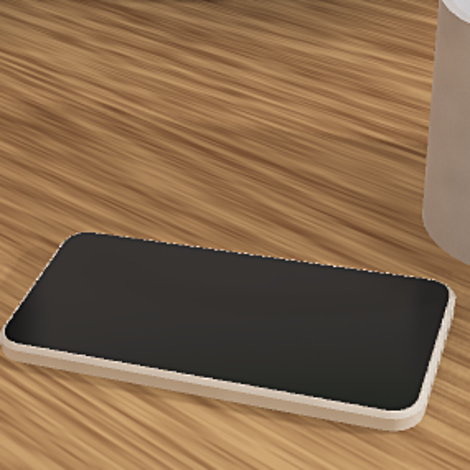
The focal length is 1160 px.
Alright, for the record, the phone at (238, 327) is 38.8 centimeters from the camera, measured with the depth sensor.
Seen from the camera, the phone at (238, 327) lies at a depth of 38.8 centimeters.
